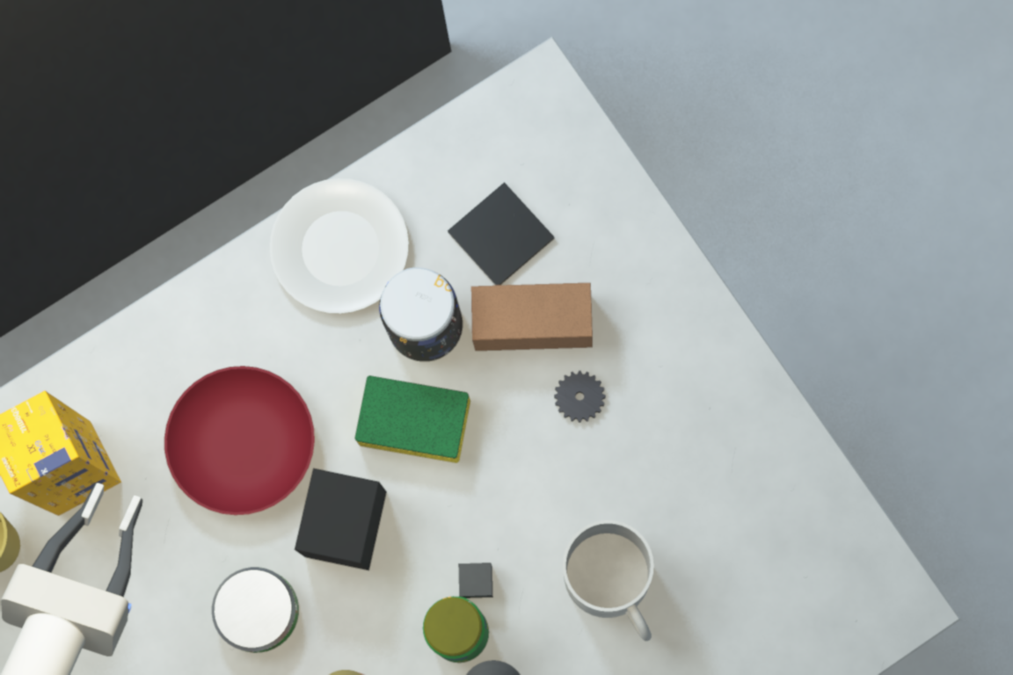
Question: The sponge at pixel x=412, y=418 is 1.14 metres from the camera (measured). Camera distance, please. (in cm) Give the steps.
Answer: Depth = 114.0 cm (as stated)
Answer: 114.0 cm
